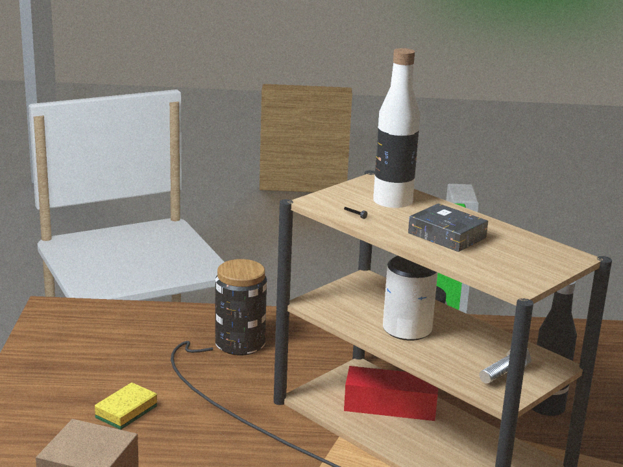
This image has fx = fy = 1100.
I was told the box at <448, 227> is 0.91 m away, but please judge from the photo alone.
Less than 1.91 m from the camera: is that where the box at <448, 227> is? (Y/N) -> Y
